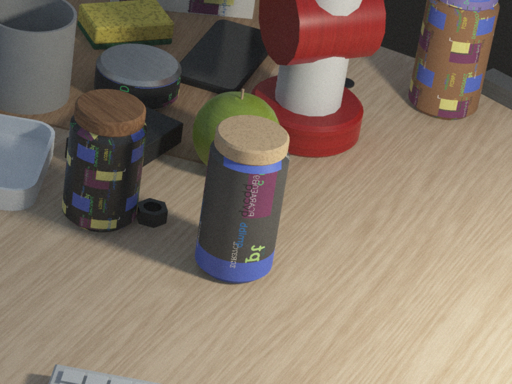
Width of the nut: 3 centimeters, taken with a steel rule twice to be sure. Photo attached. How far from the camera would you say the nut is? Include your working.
Physical size = 3.0 cm (from the question)
Edge pixels: (137, 210), (167, 215)
Size in the image = √((167 - 137)² + (215 - 210)²) = 30 px
Focal length ≈ 2020 px
Depth = focal length · physical size / size in the image = 2020 · 3.0 / 30 = 202.0 cm
